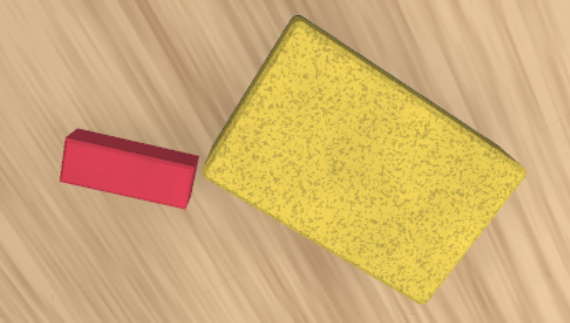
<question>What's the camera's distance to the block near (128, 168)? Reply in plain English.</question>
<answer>284 millimetres.</answer>
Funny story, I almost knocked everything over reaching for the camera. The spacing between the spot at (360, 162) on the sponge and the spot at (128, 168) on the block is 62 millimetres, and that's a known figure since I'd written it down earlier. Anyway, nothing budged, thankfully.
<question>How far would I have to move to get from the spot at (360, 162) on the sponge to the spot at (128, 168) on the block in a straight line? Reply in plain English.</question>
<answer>62 millimetres, going by the figure you gave.</answer>
